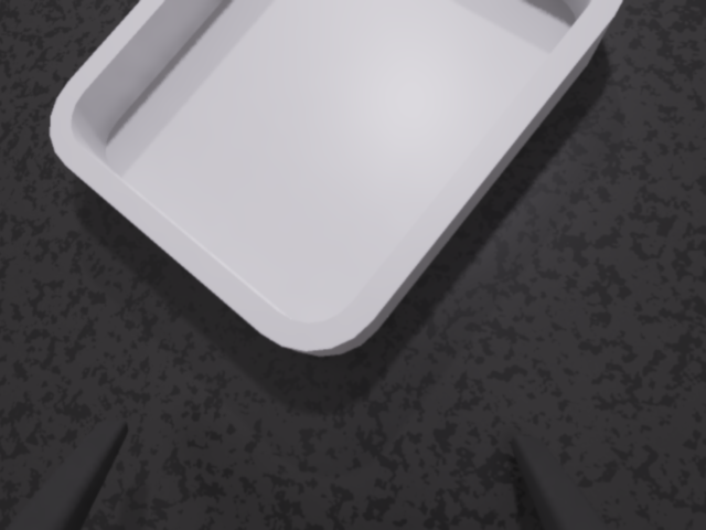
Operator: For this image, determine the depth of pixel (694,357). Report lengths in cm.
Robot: 15.5 cm
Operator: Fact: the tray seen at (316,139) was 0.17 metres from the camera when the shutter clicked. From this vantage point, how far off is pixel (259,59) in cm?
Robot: 17.9 cm
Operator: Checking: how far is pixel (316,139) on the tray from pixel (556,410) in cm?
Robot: 10.8 cm
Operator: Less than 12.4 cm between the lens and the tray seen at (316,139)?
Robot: no
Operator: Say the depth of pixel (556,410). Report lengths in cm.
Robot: 14.7 cm
